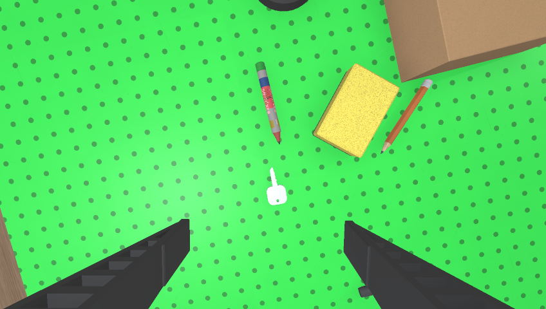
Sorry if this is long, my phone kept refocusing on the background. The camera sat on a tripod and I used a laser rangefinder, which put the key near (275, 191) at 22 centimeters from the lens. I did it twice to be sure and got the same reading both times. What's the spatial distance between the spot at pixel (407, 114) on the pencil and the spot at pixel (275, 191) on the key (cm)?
14.6
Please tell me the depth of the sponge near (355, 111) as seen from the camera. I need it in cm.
19.4
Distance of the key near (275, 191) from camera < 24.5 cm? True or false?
true
